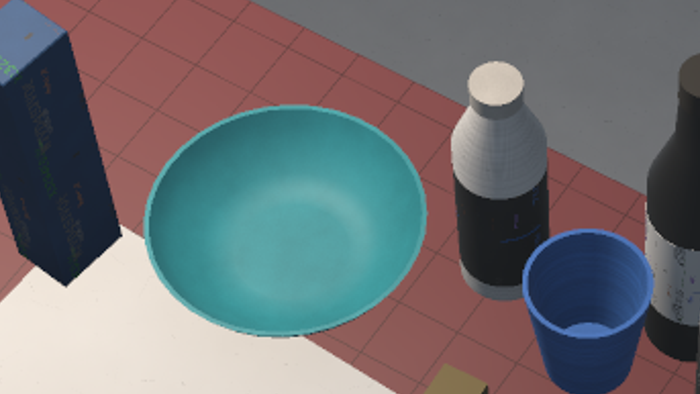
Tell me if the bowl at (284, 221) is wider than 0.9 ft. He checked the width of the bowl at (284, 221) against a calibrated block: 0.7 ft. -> Nope
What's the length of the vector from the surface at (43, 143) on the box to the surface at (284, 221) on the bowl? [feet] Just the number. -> 0.7
